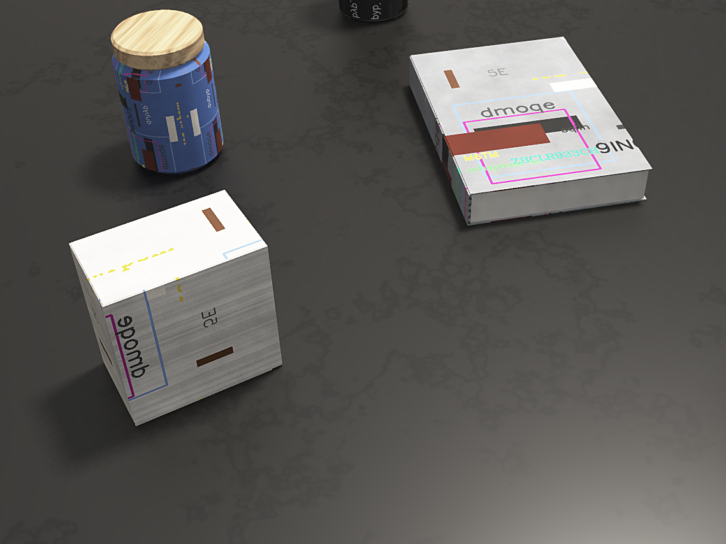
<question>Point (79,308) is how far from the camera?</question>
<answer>67.7 cm</answer>
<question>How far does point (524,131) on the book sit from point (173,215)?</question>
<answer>29.9 cm</answer>
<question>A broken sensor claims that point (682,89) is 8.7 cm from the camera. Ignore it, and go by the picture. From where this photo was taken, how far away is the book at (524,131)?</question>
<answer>76.4 cm</answer>
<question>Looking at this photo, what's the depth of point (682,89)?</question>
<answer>85.2 cm</answer>
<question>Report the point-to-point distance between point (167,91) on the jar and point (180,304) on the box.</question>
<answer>23 cm</answer>
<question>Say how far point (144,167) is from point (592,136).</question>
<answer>33.9 cm</answer>
